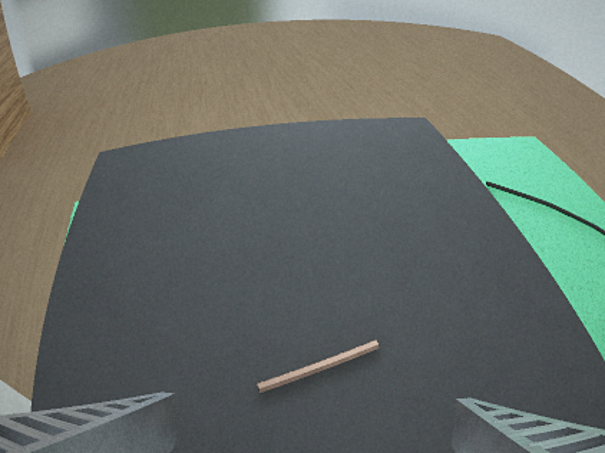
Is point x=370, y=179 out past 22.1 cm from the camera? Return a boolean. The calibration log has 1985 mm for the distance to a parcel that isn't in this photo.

true

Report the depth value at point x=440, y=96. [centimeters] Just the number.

238.7

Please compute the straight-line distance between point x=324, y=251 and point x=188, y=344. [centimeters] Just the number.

11

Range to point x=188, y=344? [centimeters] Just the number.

19.6

